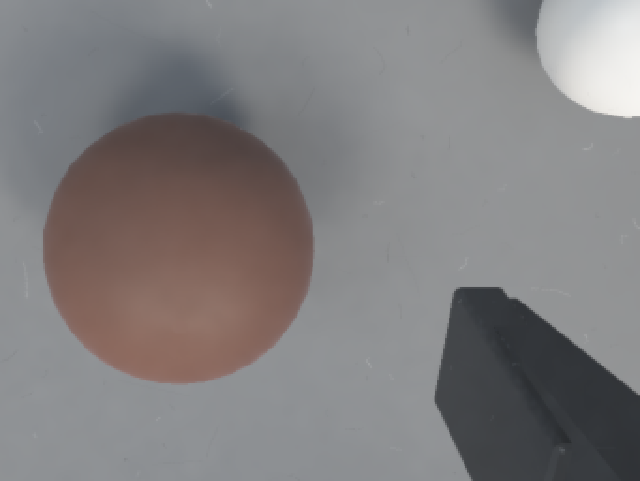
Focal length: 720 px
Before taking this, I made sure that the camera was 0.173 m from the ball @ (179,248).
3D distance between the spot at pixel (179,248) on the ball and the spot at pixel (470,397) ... 0.08 m
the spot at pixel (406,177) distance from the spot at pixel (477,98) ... 0.035 m
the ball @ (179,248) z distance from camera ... 0.173 m
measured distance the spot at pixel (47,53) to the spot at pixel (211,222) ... 0.09 m
